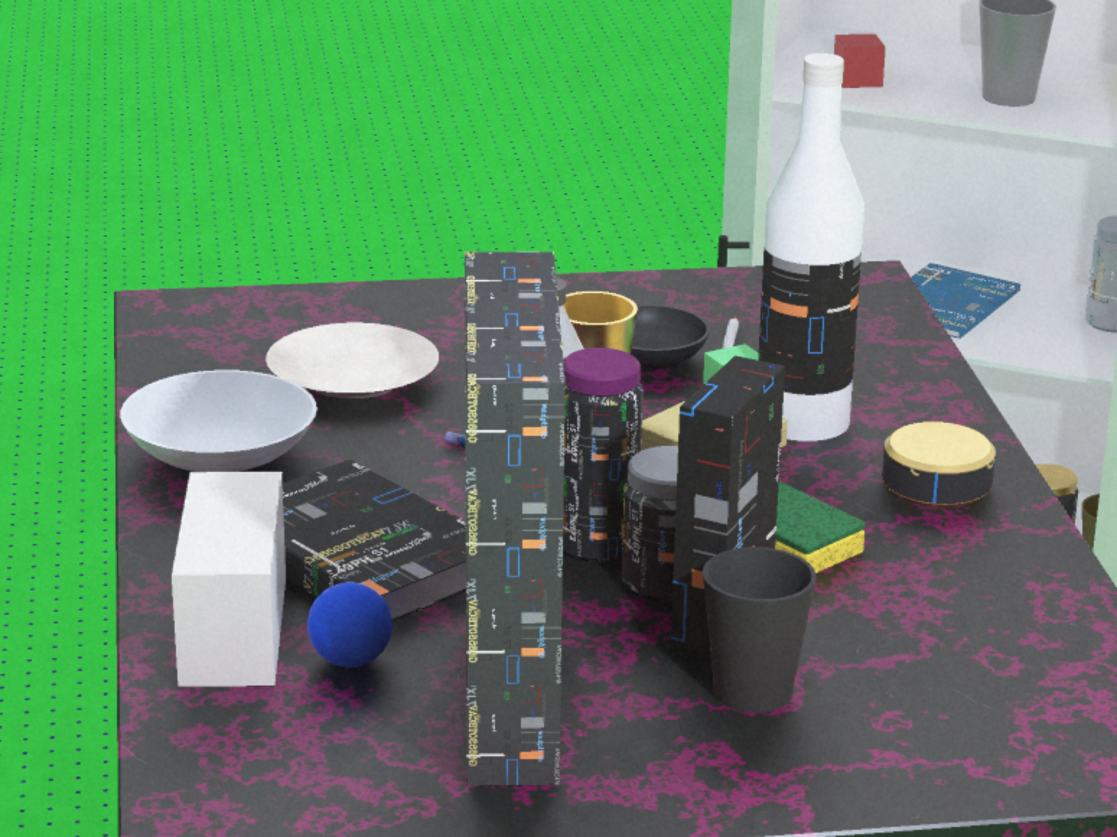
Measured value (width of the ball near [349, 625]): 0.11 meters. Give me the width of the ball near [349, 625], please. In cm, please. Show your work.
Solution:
True span ≈ 11.0 cm, as given
So the width is 11.0 cm.
